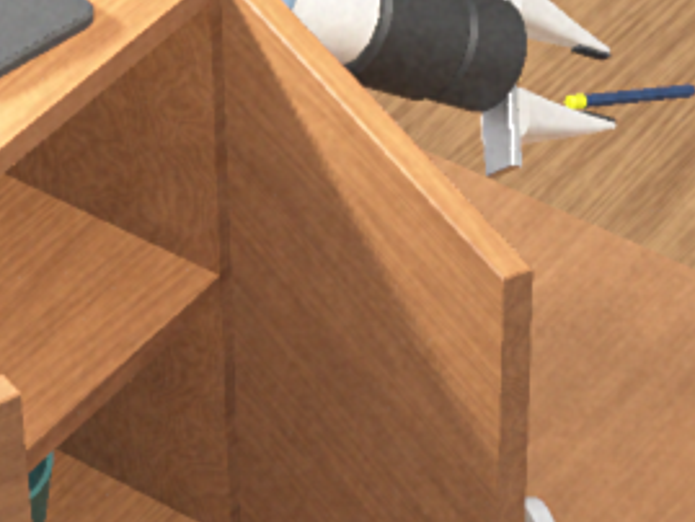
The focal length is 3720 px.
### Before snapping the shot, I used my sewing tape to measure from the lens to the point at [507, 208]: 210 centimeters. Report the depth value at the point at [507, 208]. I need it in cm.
210 centimeters

